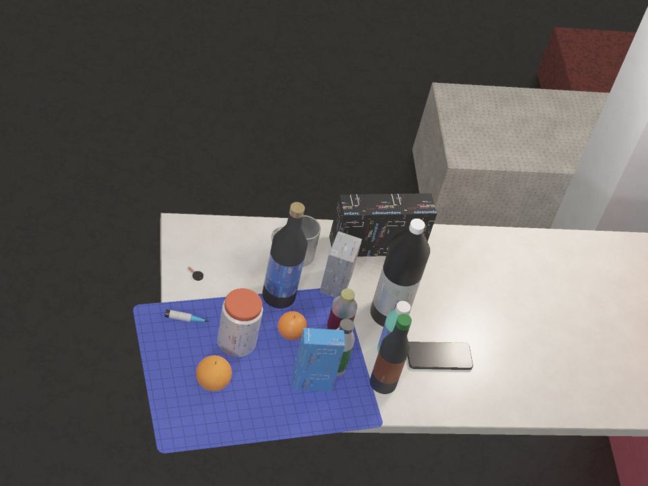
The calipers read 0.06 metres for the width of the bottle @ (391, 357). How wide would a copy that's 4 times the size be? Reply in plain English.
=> That would be 0.24 metres.
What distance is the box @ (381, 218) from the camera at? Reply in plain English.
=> It's 3.16 metres away.
